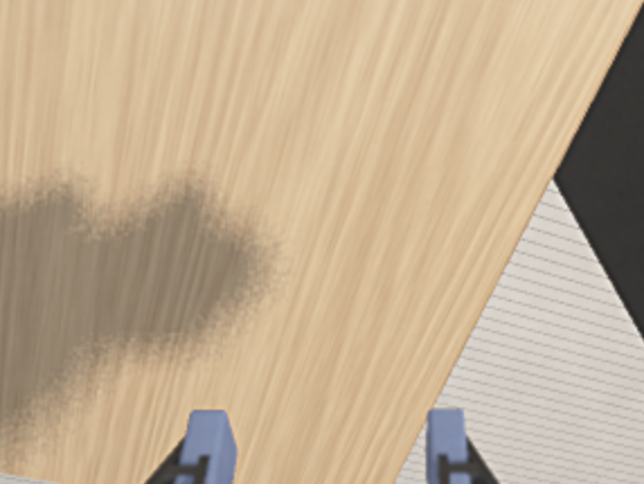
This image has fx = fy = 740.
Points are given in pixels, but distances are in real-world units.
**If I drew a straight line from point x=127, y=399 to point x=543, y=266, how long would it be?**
about 95.9 cm

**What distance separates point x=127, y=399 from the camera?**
about 31.4 cm

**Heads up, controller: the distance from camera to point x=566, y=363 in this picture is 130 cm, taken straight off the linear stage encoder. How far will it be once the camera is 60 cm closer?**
70 cm

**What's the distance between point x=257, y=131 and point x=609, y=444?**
about 136.1 cm

